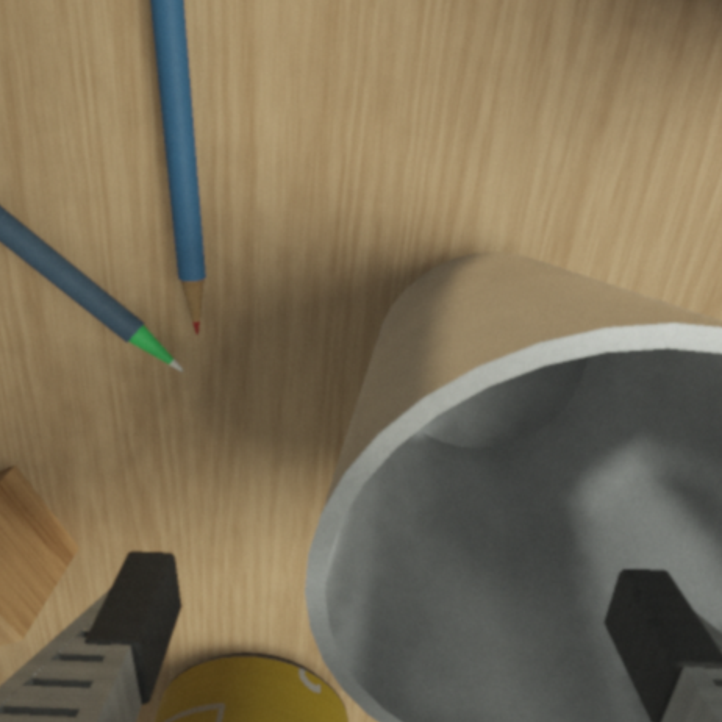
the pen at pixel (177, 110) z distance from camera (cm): 12.7
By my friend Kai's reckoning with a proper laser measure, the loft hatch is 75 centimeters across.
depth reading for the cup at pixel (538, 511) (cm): 14.7
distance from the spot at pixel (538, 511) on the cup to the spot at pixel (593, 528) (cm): 1.4
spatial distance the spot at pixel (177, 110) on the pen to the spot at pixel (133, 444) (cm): 9.8
